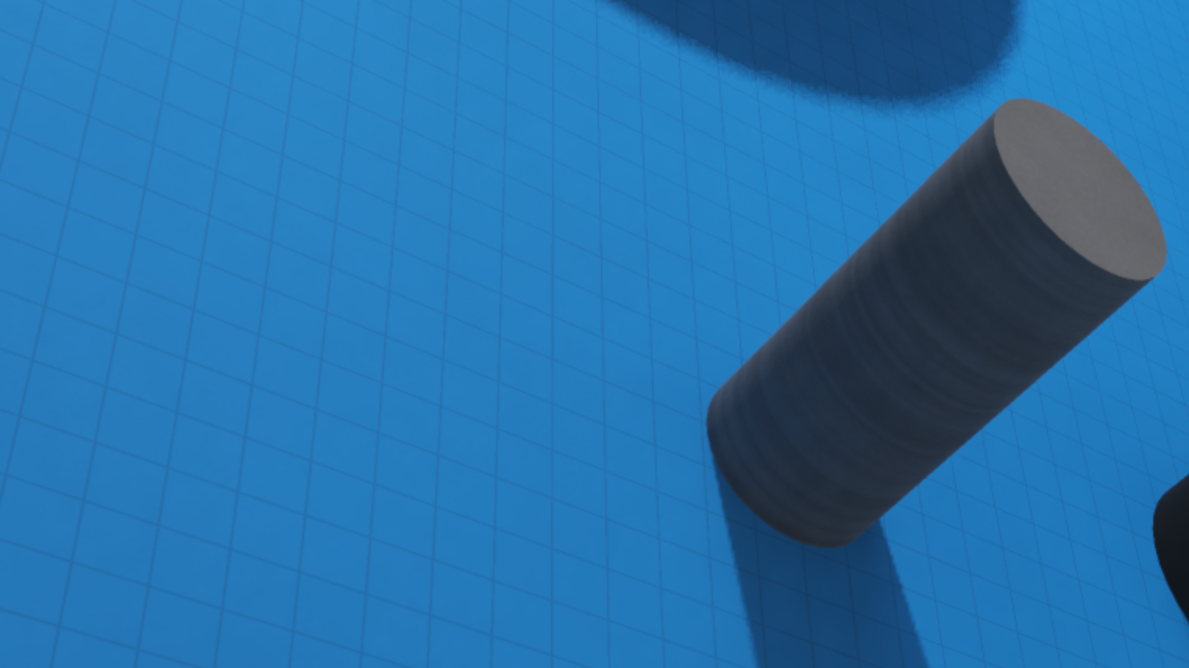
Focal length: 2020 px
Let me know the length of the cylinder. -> 3.6 in
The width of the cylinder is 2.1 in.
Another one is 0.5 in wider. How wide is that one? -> 2.6 in
